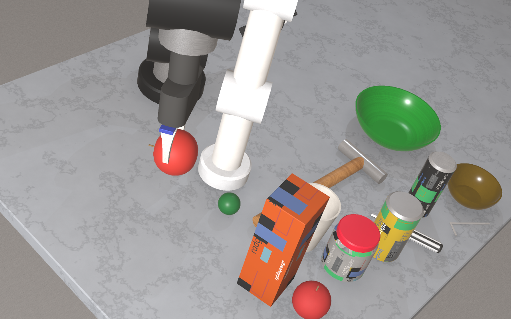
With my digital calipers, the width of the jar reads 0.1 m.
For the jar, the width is 0.1 m.
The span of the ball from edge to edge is 0.05 m.
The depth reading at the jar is 1.53 m.
